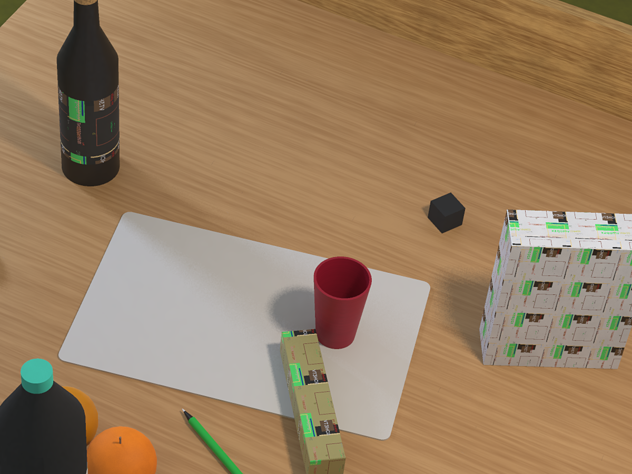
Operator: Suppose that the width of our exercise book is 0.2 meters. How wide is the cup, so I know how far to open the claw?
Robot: Around 0.06 meters, I'd say.
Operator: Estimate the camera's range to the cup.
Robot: Approximately 1.96 meters.
